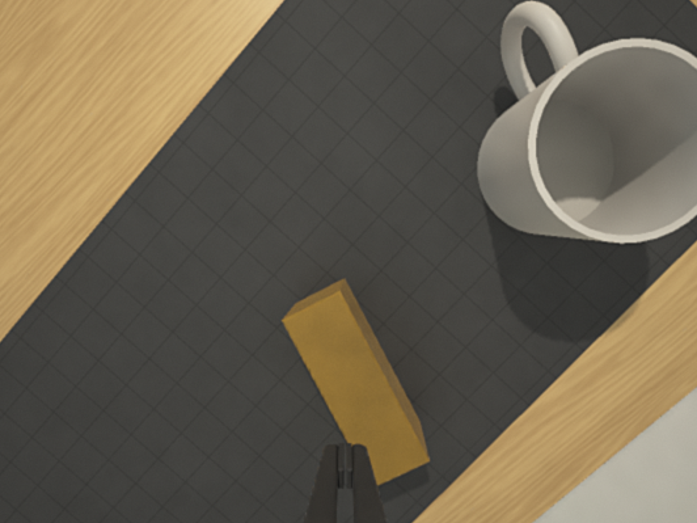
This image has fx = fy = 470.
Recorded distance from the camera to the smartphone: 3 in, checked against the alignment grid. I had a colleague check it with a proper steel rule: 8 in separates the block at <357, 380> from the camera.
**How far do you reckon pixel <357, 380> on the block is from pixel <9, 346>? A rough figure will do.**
I get 8 in.

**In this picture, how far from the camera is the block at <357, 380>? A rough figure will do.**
Based on your figure, 8 in.

